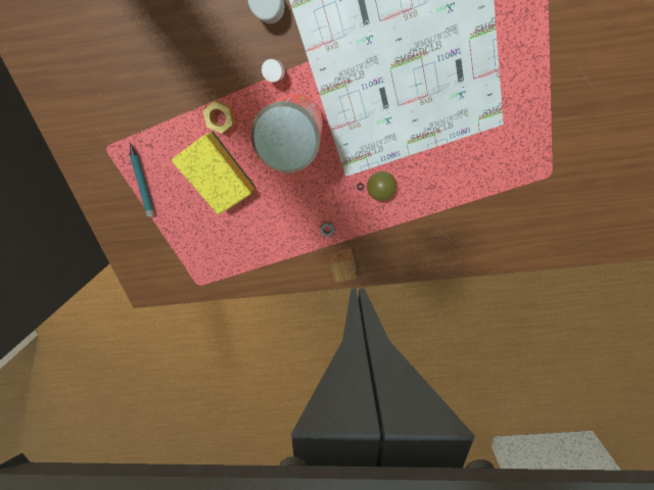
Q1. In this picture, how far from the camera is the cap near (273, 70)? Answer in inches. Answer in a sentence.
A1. The cap near (273, 70) is at a depth of 14 inches.

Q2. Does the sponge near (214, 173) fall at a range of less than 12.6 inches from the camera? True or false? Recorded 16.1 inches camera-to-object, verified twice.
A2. False

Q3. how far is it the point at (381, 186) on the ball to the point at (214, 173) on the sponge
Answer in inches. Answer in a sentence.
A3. The straight-line distance between the point at (381, 186) on the ball and the point at (214, 173) on the sponge is 8.5 inches.

